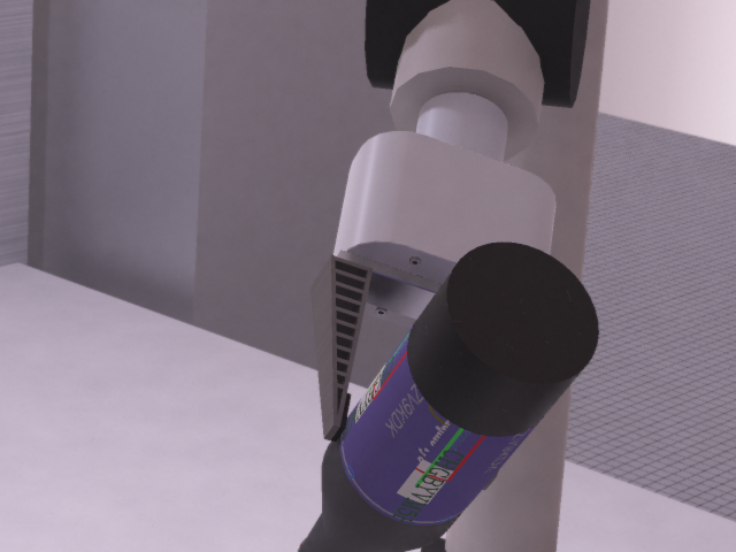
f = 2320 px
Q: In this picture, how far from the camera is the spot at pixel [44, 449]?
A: 191.4 cm
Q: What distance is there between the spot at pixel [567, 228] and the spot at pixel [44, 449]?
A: 72.8 cm
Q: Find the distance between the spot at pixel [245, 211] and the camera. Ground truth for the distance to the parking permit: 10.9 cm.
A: 232.4 cm
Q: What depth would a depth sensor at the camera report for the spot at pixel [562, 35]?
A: 103.4 cm
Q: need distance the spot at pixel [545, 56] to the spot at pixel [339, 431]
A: 21.8 cm
